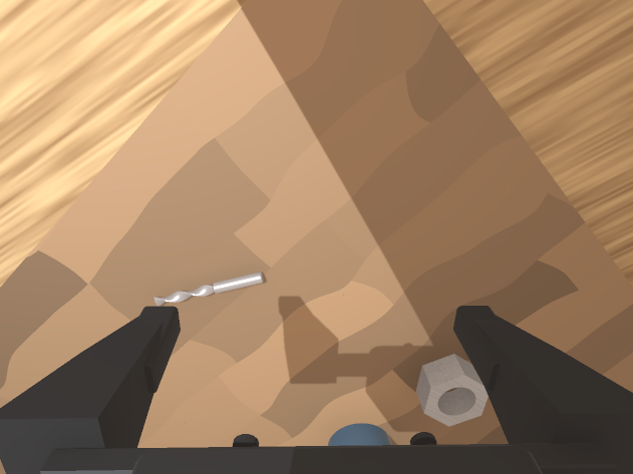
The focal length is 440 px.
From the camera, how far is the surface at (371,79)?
21.6 centimetres

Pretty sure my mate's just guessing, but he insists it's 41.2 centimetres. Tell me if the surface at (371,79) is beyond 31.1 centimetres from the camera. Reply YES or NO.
NO

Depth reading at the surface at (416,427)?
31.8 centimetres

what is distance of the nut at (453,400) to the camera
29.7 centimetres

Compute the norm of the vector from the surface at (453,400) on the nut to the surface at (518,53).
21.5 centimetres

